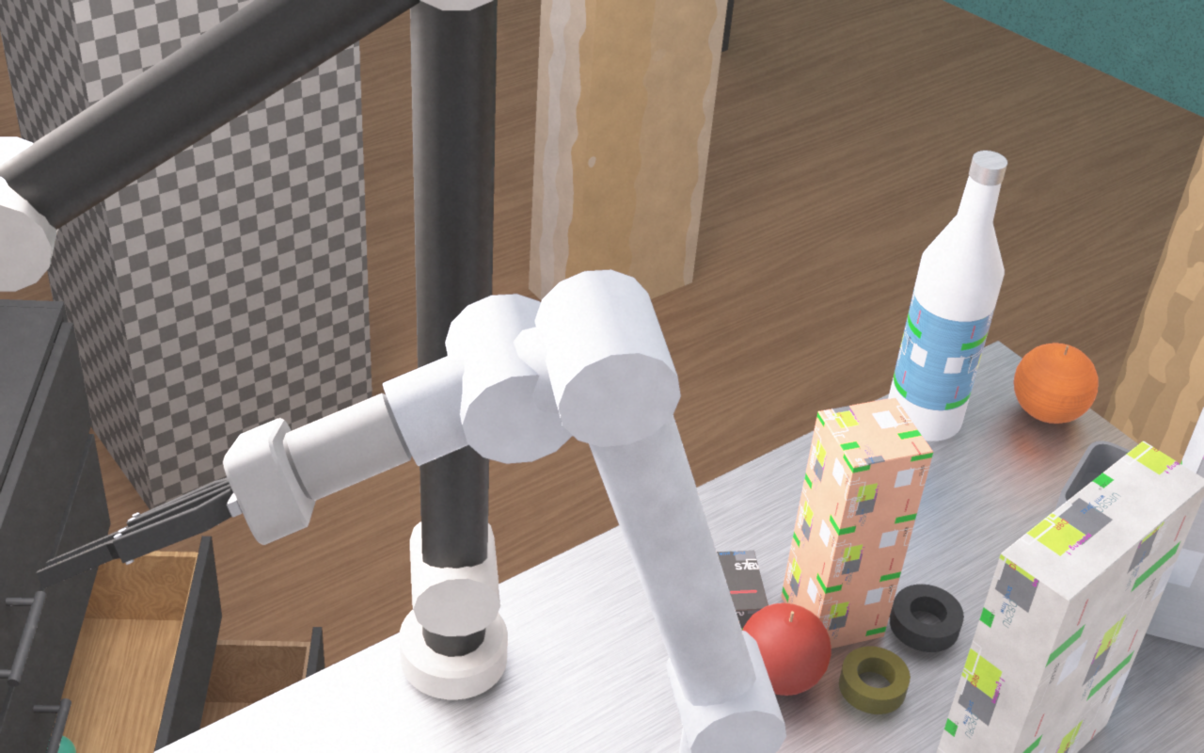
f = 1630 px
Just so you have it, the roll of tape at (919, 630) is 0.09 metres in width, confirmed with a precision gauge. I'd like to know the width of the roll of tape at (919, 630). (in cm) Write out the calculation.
True size = 9.0 cm (given)
Answer: 9.0 cm
